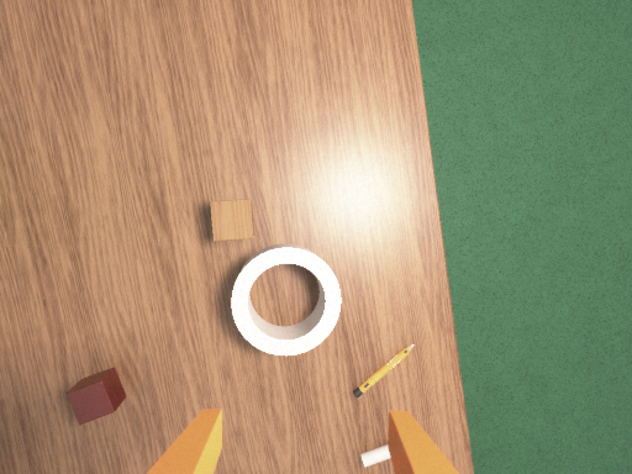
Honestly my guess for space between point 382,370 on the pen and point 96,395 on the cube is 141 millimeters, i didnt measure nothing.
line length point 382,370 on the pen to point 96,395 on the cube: 293 millimeters
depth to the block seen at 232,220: 389 millimeters
